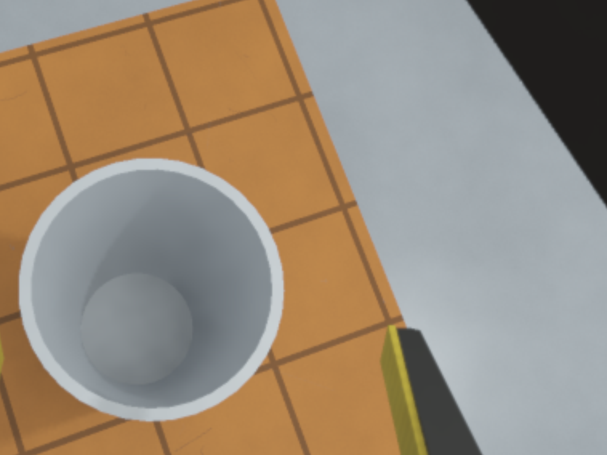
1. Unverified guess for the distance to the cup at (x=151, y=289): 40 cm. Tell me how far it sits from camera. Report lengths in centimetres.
31 cm
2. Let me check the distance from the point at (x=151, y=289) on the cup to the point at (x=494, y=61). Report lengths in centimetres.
18 cm
